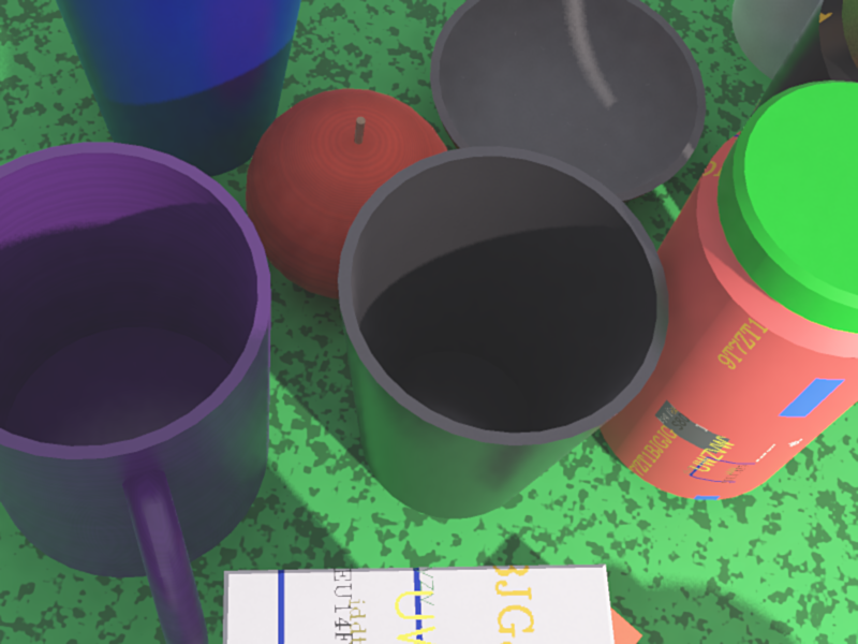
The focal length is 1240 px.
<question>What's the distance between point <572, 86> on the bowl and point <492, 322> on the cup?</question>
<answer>114 mm</answer>
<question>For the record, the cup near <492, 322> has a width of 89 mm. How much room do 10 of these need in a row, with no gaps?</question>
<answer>890 mm</answer>
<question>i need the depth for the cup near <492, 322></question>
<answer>377 mm</answer>
